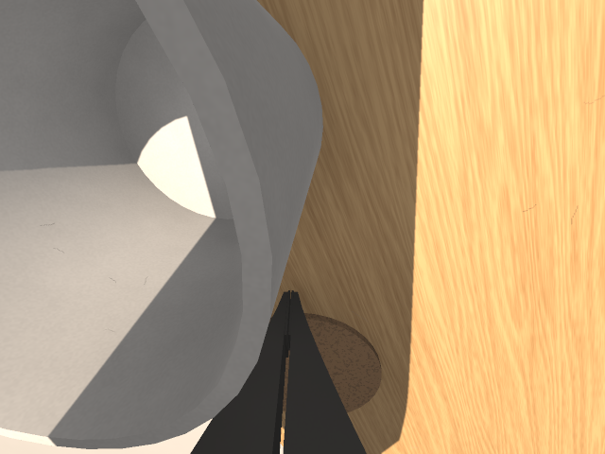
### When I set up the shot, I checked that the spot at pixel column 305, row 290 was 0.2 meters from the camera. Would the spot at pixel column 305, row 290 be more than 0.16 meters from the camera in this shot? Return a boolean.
true

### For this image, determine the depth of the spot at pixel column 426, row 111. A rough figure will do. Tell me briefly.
That's 0.14 meters.

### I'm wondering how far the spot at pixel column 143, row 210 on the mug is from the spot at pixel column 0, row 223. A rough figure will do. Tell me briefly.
Straight line: 0.06 meters.

